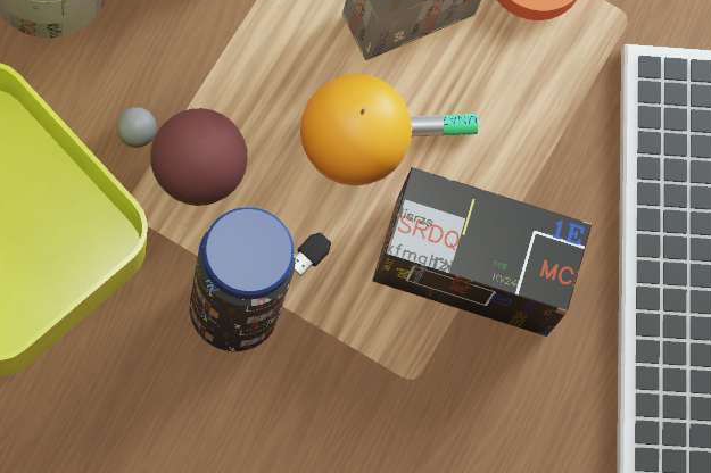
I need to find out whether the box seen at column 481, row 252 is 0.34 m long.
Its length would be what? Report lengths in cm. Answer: 13 centimetres
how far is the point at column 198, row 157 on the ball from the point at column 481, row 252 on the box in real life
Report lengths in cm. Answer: 20 centimetres
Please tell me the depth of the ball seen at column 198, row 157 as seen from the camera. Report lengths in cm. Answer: 150 centimetres
